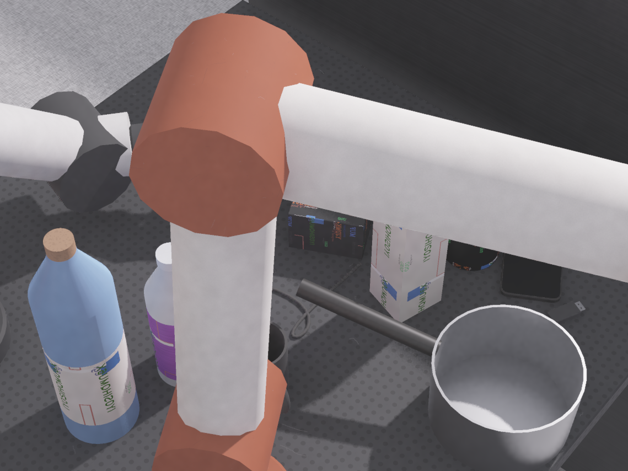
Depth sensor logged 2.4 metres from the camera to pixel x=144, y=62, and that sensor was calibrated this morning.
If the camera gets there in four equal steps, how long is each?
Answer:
0.6 metres.
